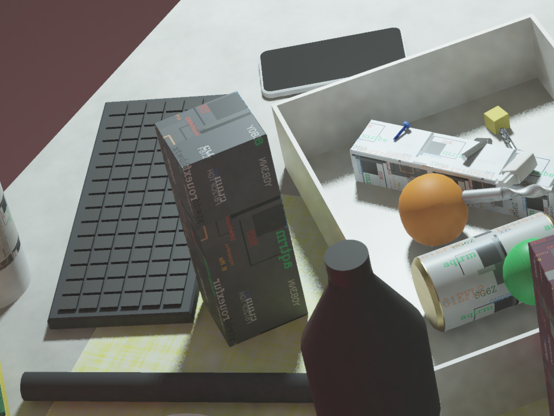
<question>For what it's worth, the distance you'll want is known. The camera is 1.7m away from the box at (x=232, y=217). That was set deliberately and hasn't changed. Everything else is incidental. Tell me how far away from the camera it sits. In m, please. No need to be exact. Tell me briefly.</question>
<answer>It's 1.7m away.</answer>
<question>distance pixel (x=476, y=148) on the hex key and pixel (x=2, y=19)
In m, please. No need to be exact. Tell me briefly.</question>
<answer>It comes to 1.8m.</answer>
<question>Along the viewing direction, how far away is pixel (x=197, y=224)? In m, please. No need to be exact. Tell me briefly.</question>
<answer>1.7m.</answer>
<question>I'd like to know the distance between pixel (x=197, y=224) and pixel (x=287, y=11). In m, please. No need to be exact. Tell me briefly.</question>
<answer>It comes to 0.5m.</answer>
